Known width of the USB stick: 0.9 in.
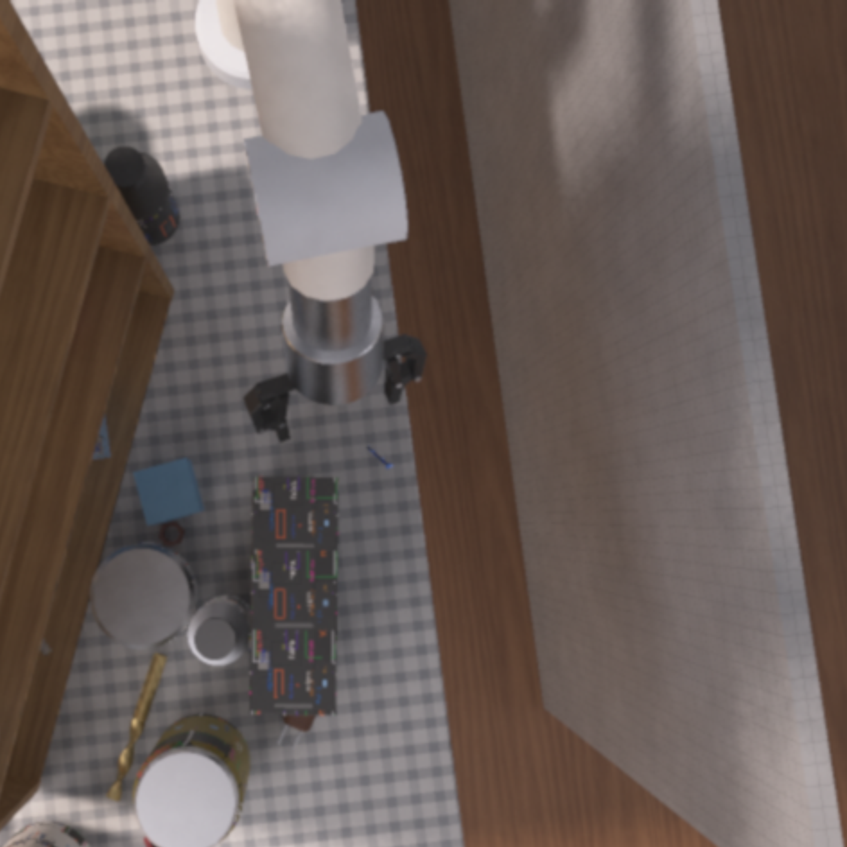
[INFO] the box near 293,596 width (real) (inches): 2.2
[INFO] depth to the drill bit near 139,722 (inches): 40.6
